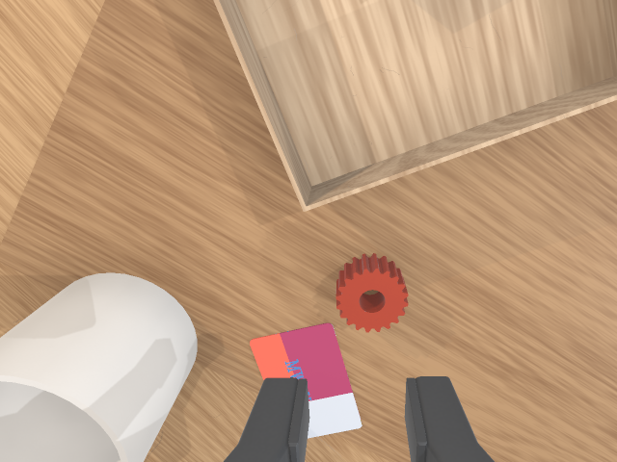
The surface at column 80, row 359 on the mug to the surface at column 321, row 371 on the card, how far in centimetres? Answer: approx. 13.8 cm
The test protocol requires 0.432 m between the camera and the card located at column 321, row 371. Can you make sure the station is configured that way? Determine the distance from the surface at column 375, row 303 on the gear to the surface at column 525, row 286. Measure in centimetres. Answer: approx. 9.2 cm
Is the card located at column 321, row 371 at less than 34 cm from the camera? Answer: yes
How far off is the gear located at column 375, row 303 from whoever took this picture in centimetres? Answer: approx. 24.4 cm
